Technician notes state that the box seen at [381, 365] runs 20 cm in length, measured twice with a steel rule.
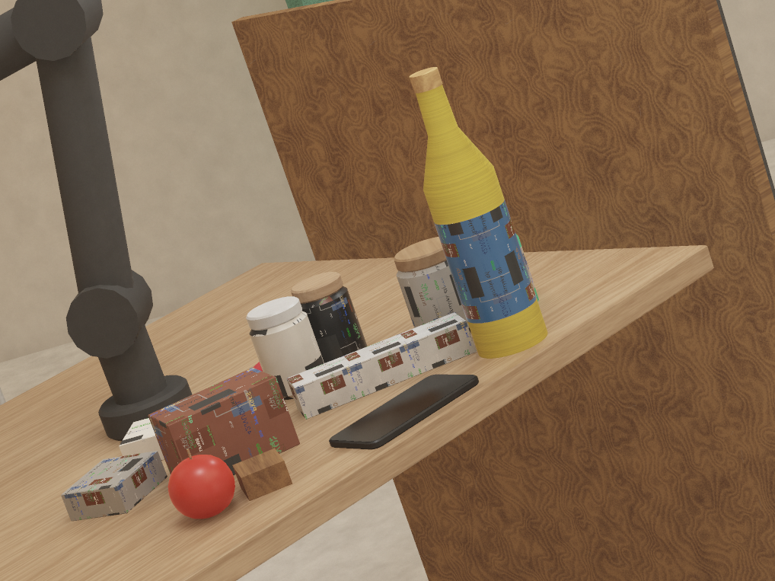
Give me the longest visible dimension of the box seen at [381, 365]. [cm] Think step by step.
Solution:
Actual span ≈ 20.0 cm (given)
Answer: 20.0 cm
